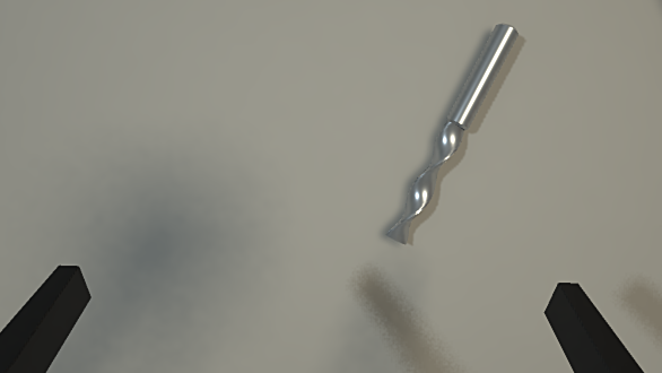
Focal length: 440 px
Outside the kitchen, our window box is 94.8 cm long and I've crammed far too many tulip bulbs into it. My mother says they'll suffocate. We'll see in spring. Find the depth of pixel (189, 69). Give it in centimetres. About 17.1 cm from the camera.
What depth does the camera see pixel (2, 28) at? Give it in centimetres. Approximately 18.2 cm.
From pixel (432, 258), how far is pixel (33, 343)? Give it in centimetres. The distance is about 12.3 cm.
